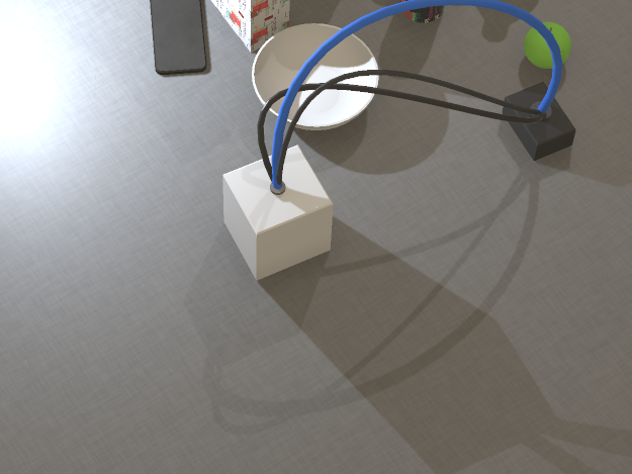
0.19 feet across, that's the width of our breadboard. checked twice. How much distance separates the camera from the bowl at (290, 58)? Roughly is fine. approx. 9 feet
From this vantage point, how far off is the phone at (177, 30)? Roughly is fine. approx. 9 feet
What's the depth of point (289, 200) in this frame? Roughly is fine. approx. 8 feet
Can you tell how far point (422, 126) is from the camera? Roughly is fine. approx. 9 feet
